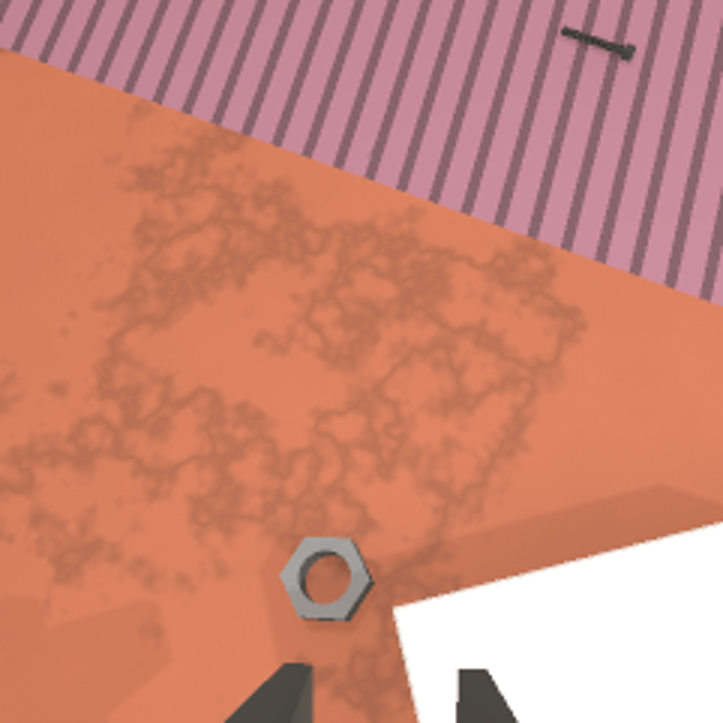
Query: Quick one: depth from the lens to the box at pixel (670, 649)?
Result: 20.3 centimetres
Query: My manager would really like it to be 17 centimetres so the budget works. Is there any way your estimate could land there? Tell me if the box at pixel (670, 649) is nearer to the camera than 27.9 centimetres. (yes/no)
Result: Yes
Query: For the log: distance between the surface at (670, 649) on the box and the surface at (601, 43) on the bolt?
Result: 17.8 centimetres
